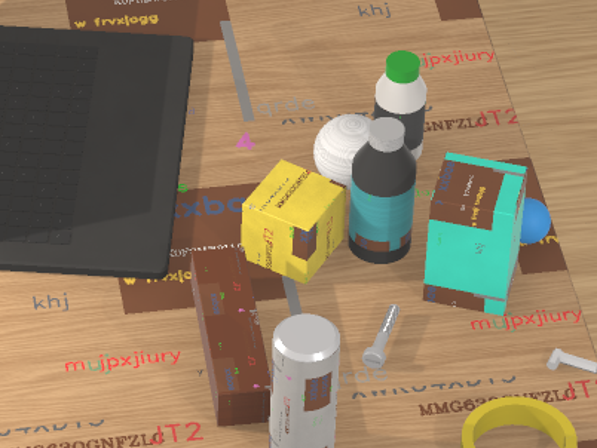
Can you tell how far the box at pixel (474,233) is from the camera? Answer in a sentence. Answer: The box at pixel (474,233) sits about 2.73 m away.
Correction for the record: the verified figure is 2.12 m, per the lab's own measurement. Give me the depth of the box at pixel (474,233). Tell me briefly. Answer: From what you told me, 2.12 m.
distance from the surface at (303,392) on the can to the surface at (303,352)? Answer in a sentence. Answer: It comes to 0.03 m.
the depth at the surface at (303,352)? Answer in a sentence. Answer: That's 1.99 m.
